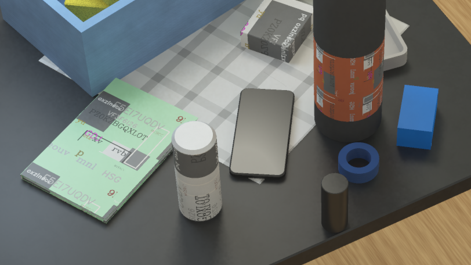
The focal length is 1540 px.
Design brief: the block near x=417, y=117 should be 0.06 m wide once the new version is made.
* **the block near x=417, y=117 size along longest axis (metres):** 0.08
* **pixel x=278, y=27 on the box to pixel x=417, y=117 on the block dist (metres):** 0.25
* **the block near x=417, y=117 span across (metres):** 0.05
